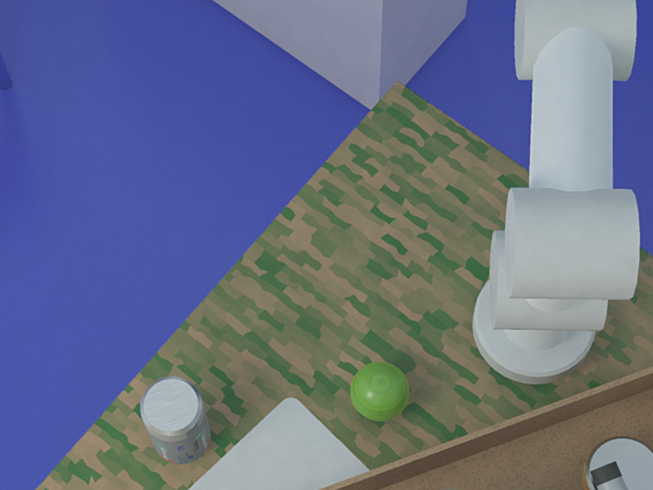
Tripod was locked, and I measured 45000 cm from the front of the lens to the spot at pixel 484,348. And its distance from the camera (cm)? About 179 cm, going by the photo. Is 45000 cm a typo?
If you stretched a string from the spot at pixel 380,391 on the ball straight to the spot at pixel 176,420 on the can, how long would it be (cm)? 23 cm
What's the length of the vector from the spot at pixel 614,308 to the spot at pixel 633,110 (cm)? 111 cm
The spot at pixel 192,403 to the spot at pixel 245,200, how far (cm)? 117 cm
